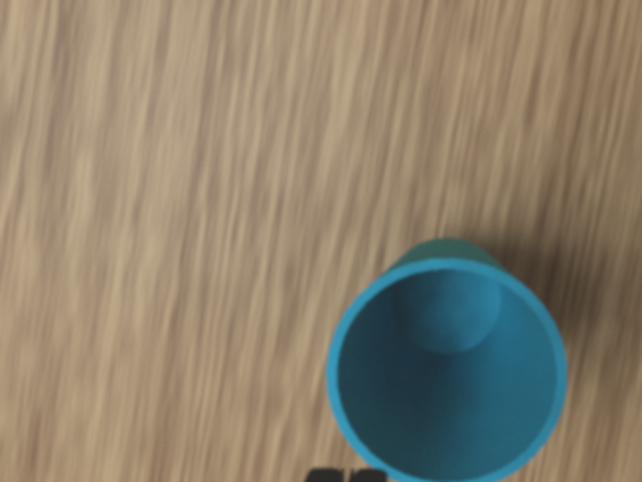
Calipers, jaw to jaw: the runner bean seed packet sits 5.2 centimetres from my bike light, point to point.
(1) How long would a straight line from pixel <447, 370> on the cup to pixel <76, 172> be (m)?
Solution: 0.163 m.
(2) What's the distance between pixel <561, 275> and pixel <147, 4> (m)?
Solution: 0.191 m.
